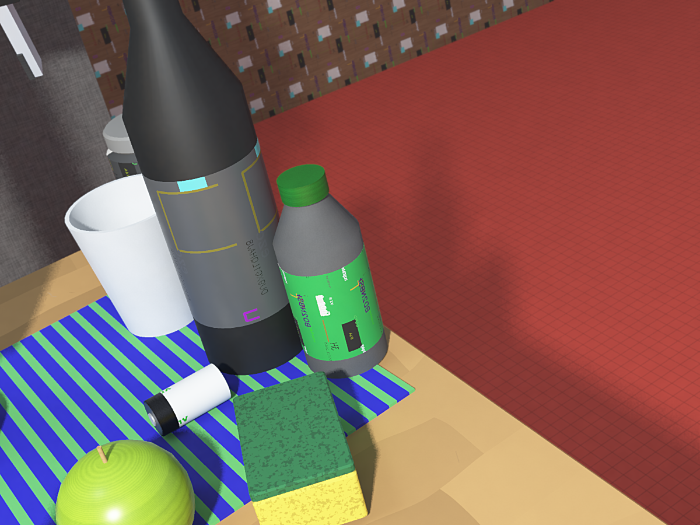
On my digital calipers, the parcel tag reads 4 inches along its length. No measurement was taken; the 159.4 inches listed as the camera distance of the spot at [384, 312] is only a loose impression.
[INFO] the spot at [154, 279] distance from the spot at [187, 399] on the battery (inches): 4.5
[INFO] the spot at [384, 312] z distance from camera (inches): 91.6
